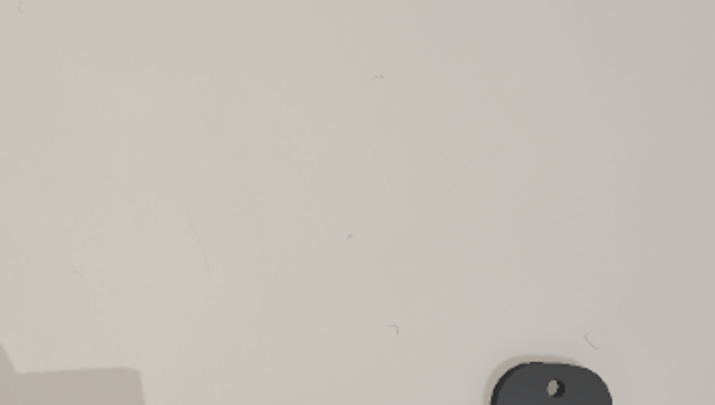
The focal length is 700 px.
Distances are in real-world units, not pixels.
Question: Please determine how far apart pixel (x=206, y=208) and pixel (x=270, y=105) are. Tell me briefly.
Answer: Around 1 inch, point to point.

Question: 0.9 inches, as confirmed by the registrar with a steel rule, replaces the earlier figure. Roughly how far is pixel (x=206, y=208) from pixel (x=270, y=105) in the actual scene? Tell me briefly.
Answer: It's 0.9 inches, as stated.

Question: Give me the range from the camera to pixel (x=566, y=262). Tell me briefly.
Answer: That's 5.7 inches.

